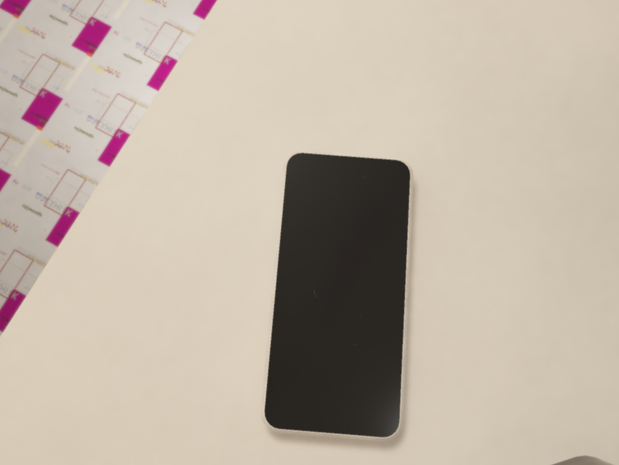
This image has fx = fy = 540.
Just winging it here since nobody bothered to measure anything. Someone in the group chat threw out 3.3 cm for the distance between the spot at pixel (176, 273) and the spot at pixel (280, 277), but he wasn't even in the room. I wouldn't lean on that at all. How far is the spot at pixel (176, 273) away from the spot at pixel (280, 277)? 5.6 cm
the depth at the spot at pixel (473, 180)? 29.3 cm
